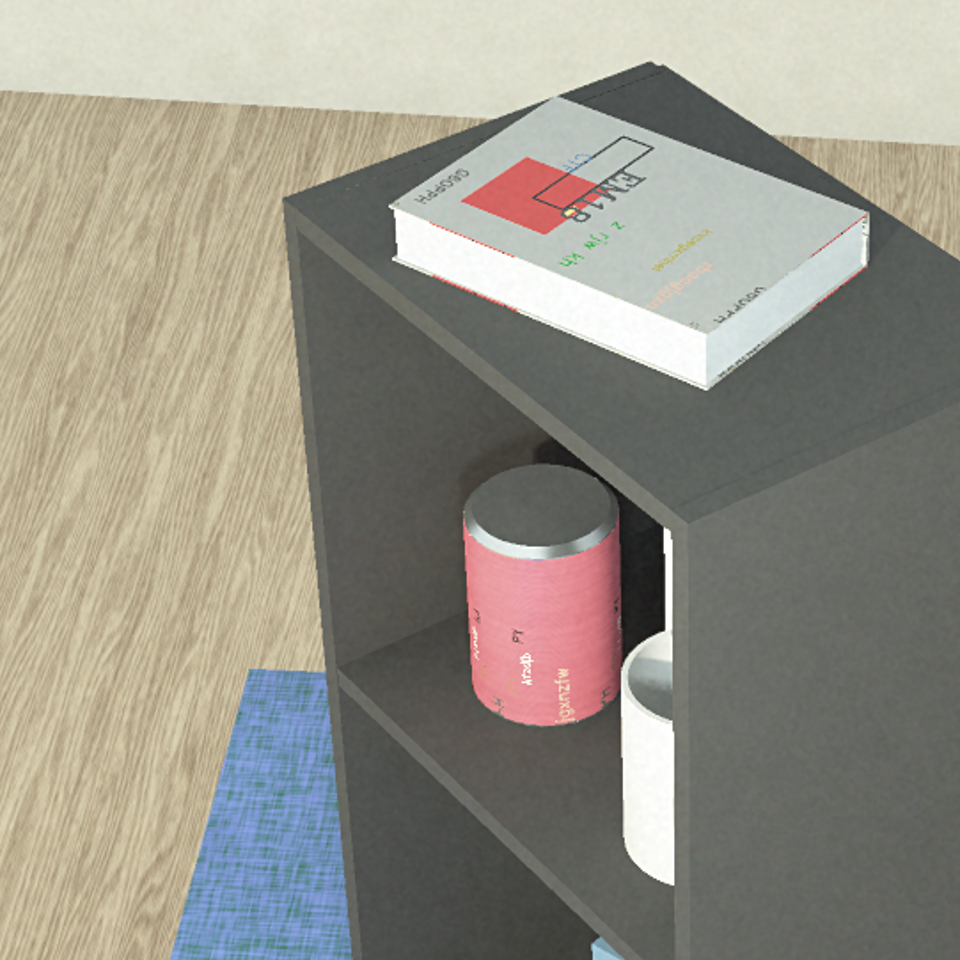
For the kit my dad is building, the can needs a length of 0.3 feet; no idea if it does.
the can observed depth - 5.3 feet
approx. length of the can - 0.4 feet
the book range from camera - 4.8 feet
